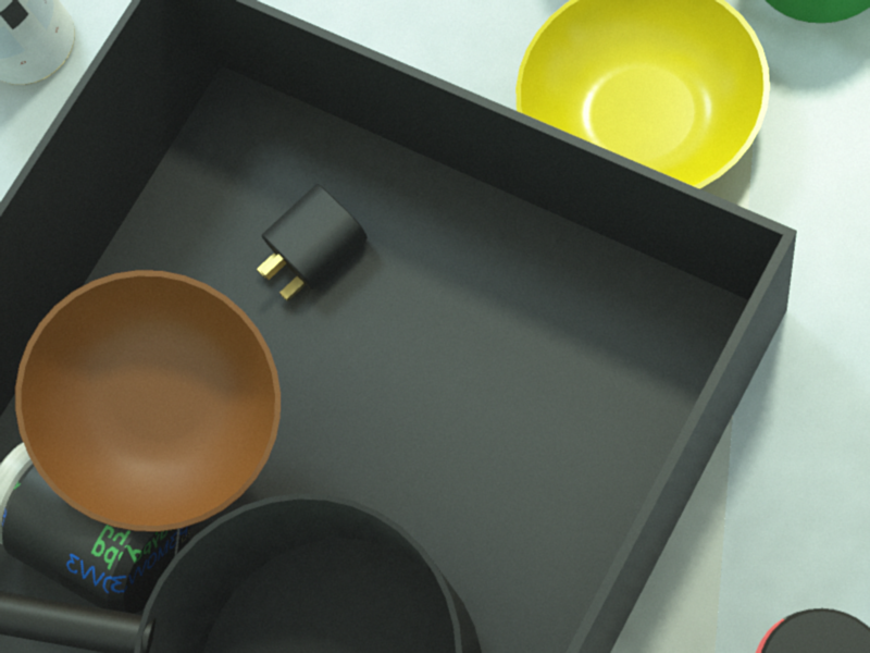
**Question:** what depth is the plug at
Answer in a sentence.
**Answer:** The plug sits about 0.919 m away.

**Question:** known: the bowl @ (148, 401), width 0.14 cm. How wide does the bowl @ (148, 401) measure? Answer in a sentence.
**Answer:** I think there's been a mix-up: it looks like 0.139 m, not 0.14 cm.

